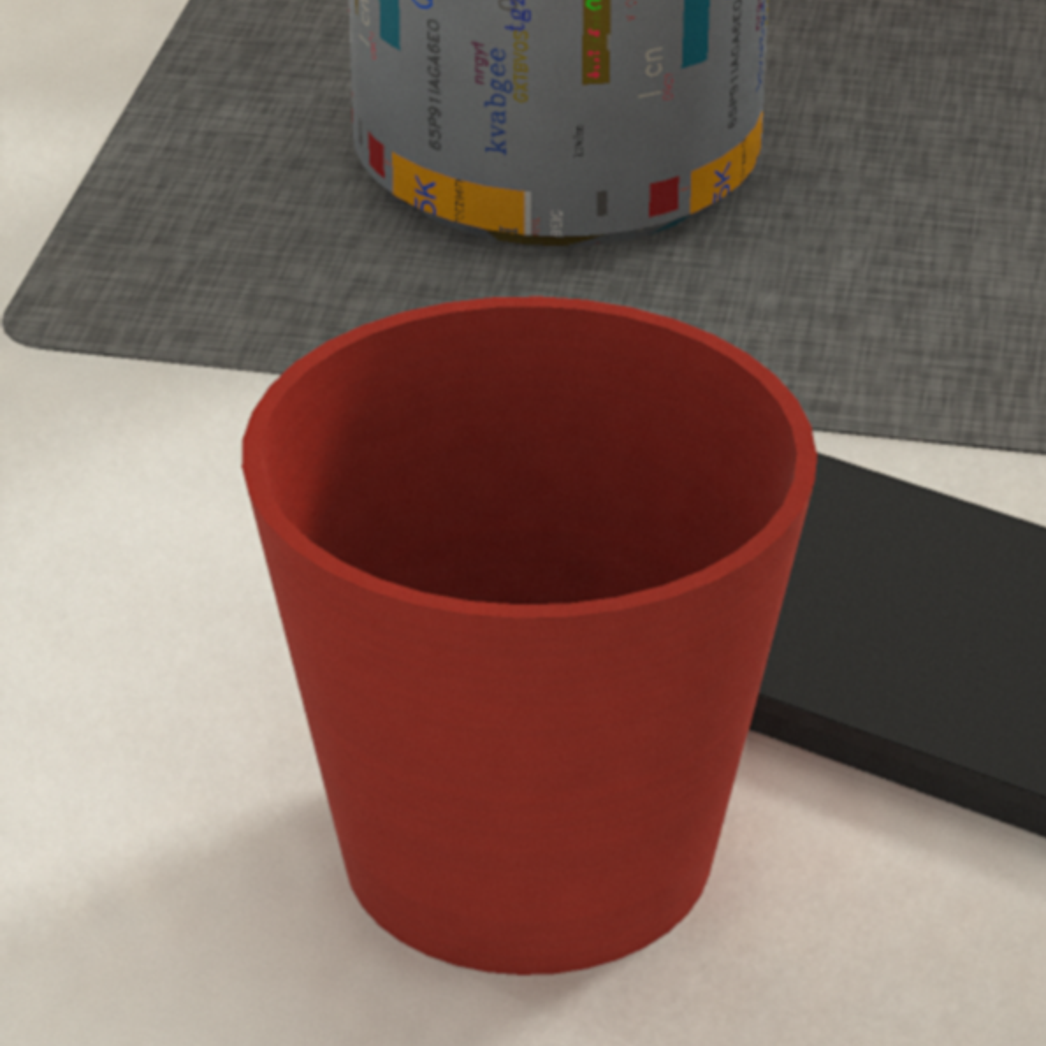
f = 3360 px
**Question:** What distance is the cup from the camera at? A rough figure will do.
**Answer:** It's 0.48m away.

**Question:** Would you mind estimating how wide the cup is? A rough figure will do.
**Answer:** My estimate is 0.08m.

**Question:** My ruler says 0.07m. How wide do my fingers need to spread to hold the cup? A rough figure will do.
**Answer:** 0.07m

